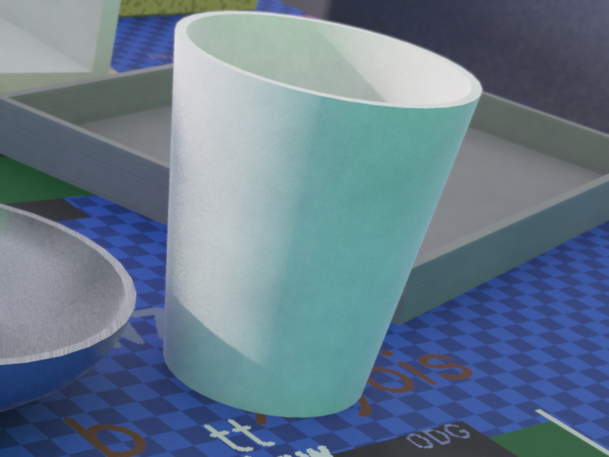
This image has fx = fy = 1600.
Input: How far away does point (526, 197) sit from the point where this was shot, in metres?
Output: approx. 0.693 meters
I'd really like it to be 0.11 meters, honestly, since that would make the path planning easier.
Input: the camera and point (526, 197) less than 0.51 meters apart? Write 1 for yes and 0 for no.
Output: 0
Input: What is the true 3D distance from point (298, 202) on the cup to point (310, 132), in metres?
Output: approx. 0.021 meters
